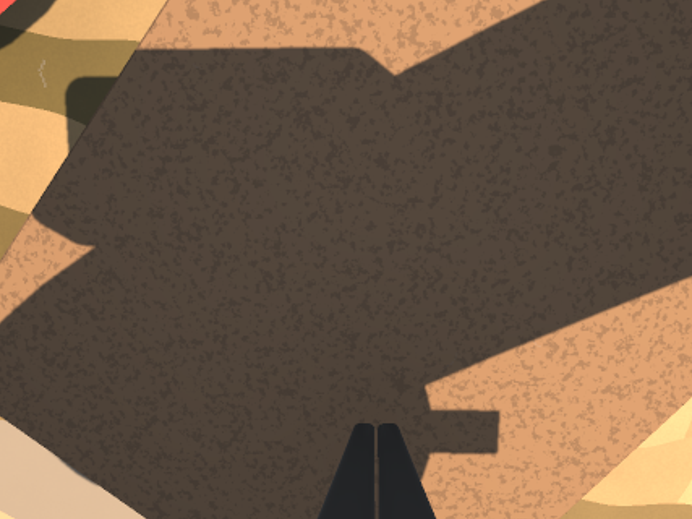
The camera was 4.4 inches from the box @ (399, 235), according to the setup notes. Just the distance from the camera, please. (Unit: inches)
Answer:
The depth is 4.4 inches.
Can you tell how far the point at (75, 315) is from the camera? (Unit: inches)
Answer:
That's 4.9 inches.
